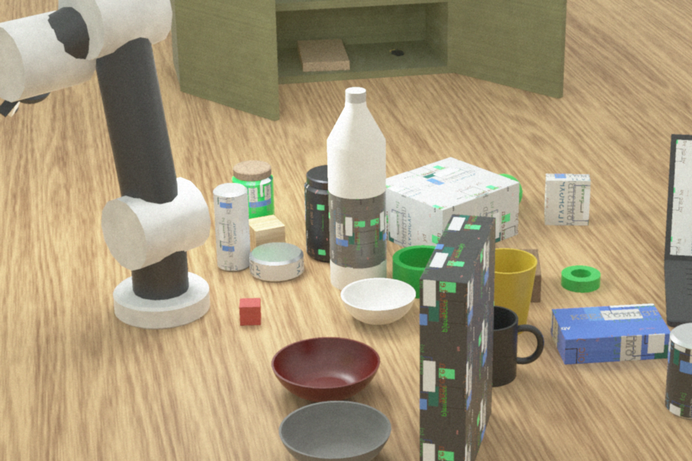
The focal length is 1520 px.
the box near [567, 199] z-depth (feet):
8.4
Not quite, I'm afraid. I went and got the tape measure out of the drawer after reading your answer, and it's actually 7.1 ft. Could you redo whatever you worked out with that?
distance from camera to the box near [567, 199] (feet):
7.1
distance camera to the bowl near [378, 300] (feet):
6.3
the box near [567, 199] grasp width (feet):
0.2
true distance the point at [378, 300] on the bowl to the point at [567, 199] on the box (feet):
1.2
